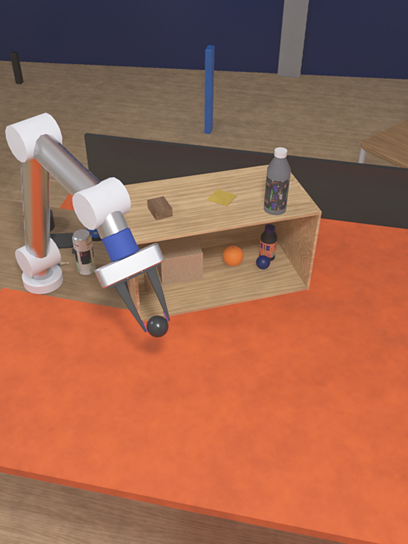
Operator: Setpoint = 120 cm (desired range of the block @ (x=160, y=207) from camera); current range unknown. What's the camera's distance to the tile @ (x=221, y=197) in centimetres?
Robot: 158 cm.
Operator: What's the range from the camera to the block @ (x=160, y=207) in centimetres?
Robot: It's about 150 cm away.
